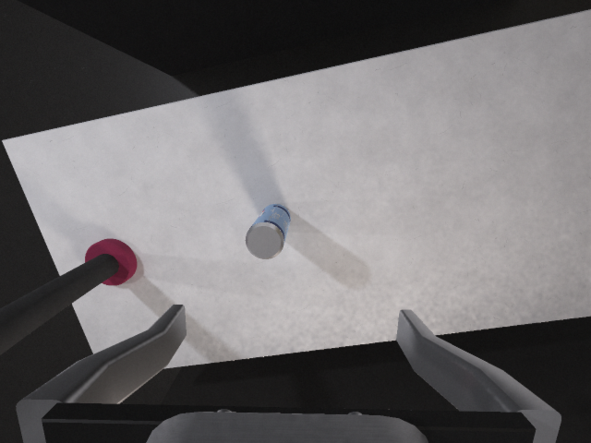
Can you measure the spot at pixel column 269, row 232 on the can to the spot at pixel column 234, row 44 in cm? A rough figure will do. 94
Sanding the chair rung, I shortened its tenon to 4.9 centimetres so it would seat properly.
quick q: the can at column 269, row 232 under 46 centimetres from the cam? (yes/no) yes
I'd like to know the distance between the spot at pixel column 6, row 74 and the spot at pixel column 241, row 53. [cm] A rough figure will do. 108
